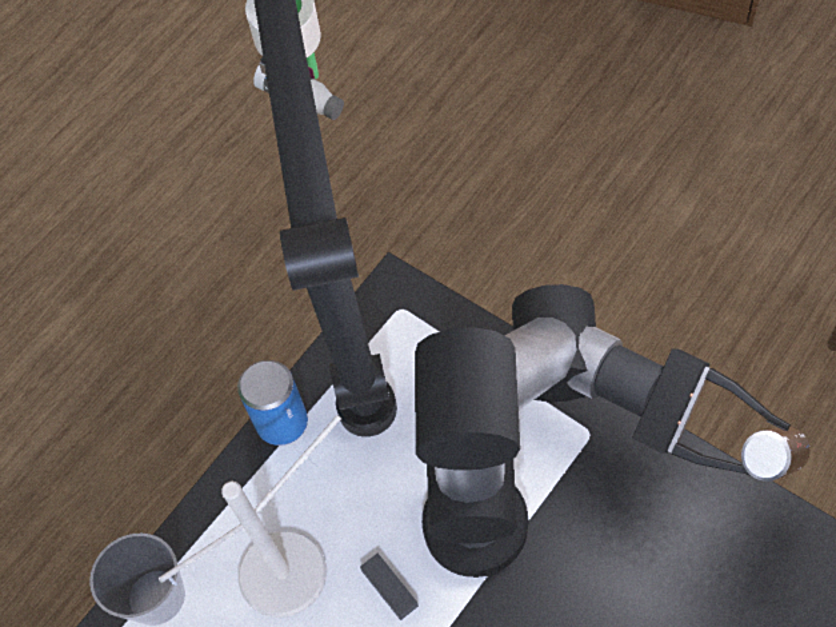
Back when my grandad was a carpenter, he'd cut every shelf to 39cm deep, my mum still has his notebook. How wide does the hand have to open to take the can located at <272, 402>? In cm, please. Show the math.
Distance from the camera ≈ 151.7 cm
Edge pixels: (248, 414), (296, 390)
Size in pixels = √((296 − 248)² + (414 − 390)²) = 54 px
Focal length ≈ 1270 px
Real size = distance from the camera × size in pixels ÷ focal length = 151.7 × 54 ÷ 1270 = 6.5 cm
